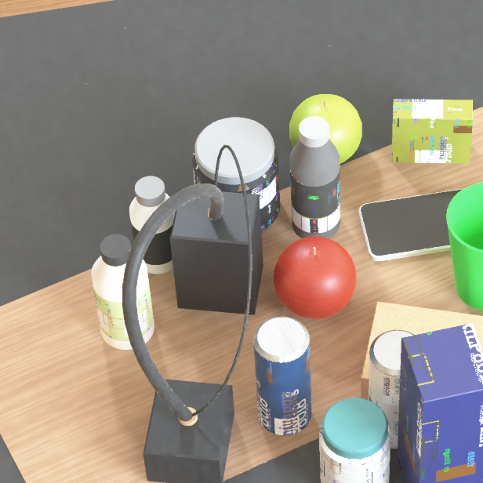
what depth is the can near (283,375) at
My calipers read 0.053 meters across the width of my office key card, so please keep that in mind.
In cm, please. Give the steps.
Real size ≈ 5.1 cm
Edge pixels: (255, 377), (310, 375)
Size in the image = √((310 - 255)² + (377 - 375)²) = 55 px
Focal length ≈ 2100 px
Depth = focal length × real size / size in the image = 2100 × 5.1 / 55 = 194.7 cm
